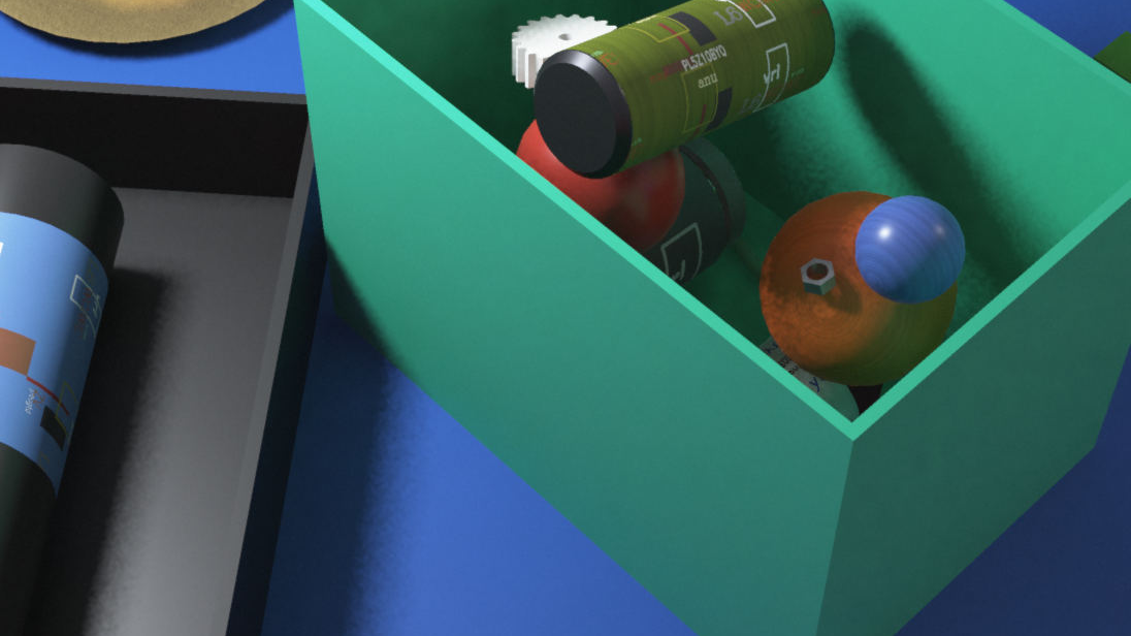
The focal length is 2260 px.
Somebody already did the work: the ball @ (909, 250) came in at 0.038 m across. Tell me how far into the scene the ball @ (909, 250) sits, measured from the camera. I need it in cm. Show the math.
Physical span = 3.8 cm (as stated)
Edge pixels: (855, 250), (964, 250)
Apparent span = 964 - 855 = 109 px
Depth = focal length * physical span / apparent span = 2260 * 3.8 / 109 = 78.8 cm
